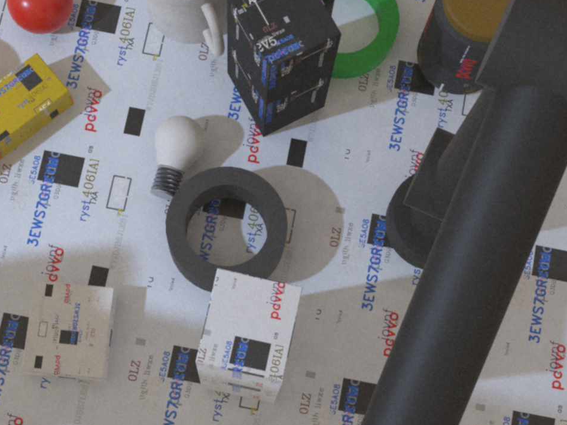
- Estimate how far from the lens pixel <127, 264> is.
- Maybe 110 centimetres.
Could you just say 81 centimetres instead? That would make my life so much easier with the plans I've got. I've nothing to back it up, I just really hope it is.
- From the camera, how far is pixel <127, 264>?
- Its depth is about 110 centimetres.
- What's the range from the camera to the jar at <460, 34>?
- 103 centimetres, roughly.
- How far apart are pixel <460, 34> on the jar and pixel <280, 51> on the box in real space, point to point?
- About 18 centimetres, straight-line.
